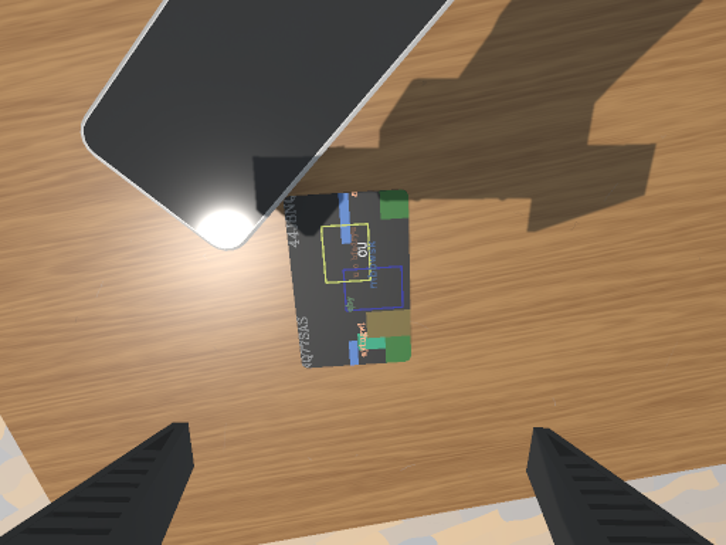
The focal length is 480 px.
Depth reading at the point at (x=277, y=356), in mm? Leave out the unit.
235
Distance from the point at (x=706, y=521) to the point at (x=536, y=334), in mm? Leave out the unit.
181
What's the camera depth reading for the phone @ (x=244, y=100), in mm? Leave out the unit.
184
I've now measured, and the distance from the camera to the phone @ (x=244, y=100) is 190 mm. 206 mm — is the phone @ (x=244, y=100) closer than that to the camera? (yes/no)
Yes.
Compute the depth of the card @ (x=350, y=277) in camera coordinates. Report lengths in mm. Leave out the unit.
228
